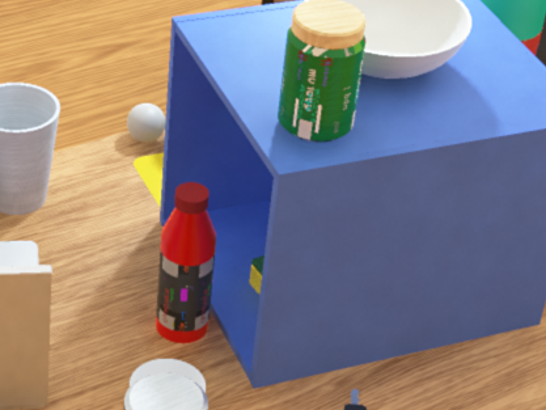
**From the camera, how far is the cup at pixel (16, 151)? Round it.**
approximately 1.5 m

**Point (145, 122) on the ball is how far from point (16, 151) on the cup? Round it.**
approximately 0.2 m

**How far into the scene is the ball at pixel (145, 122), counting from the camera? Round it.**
approximately 1.6 m

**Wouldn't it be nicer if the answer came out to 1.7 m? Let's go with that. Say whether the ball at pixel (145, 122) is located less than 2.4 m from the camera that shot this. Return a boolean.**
true

